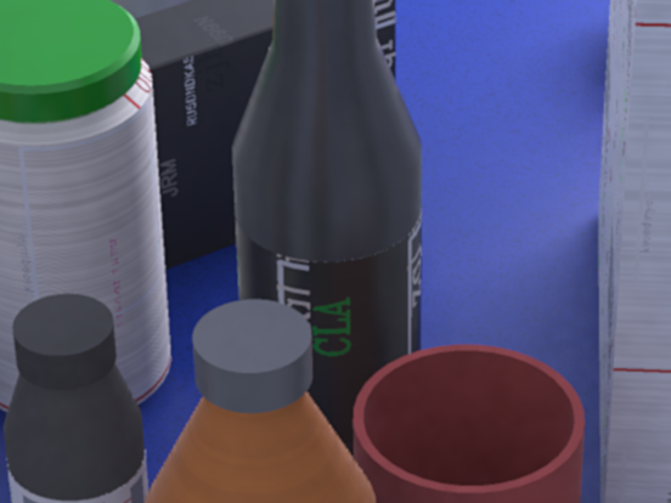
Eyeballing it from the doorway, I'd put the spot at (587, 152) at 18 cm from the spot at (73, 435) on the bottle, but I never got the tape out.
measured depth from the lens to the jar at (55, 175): 85 cm.
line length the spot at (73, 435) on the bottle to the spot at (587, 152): 36 cm.
